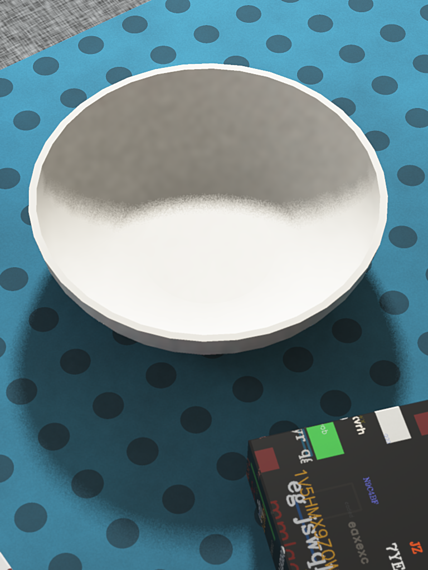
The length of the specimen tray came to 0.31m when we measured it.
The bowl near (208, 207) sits 0.61m from the camera.
